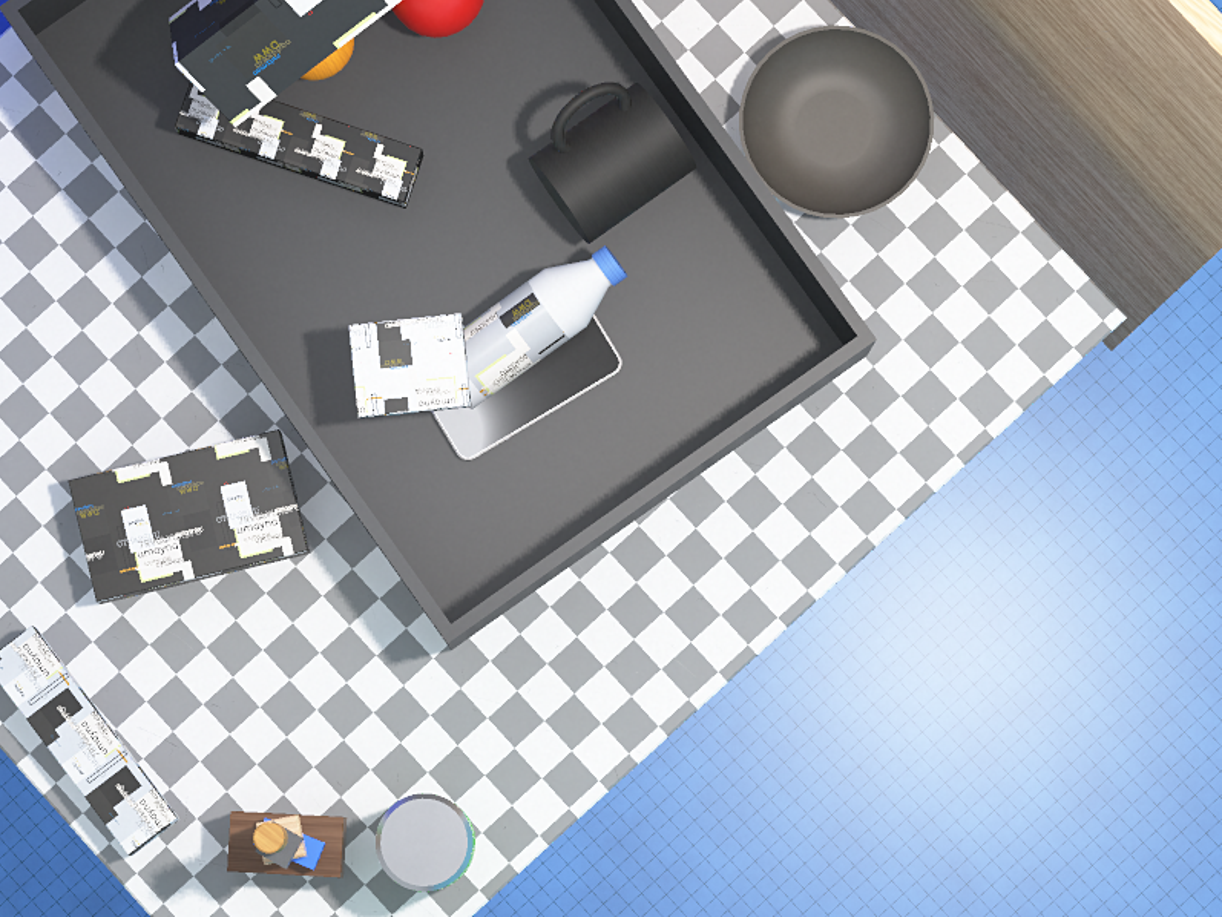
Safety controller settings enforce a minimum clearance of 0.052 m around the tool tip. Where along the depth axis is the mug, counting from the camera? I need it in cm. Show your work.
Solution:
Physical span ≈ 10.7 cm
Opposite edges: (550, 192), (662, 113)
Span in pixels = √((662 - 550)² + (192 - 113)²) = 137 px
Focal length ≈ 4760 px
Distance from the camera = focal length × physical span / span in pixels = 4760 × 10.7 / 137 = 371.8 cm
